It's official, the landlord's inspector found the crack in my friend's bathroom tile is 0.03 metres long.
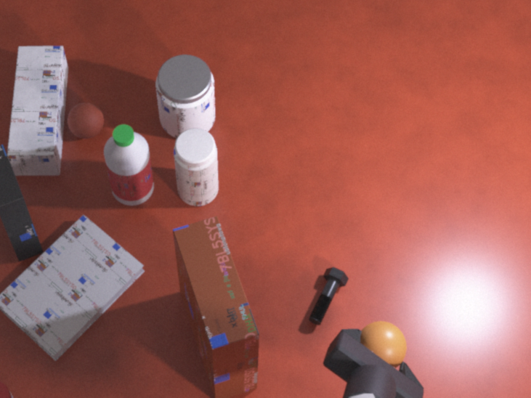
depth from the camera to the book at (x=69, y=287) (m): 1.68
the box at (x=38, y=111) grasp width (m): 0.08
